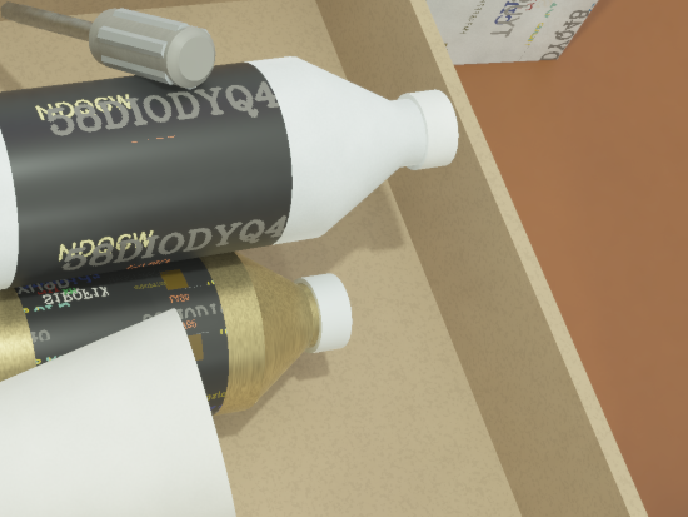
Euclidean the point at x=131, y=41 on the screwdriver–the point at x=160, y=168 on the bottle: 5 cm
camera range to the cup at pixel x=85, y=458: 60 cm
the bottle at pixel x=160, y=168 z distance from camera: 65 cm
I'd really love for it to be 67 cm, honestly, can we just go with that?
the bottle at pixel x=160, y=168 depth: 65 cm
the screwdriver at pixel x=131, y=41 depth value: 67 cm
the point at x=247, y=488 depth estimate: 73 cm
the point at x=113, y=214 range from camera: 64 cm
